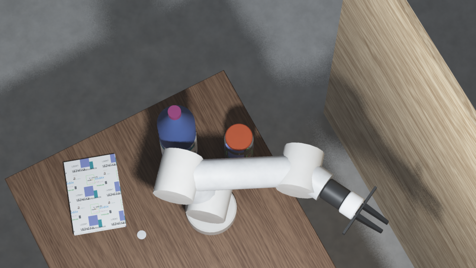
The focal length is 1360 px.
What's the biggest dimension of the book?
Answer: I'd say 0.19 meters.
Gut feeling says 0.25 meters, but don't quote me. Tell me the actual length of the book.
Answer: It's about 0.19 meters long.
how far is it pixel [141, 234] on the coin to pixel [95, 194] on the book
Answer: Somewhere around 0.15 meters.
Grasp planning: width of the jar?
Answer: Around 0.07 meters across.
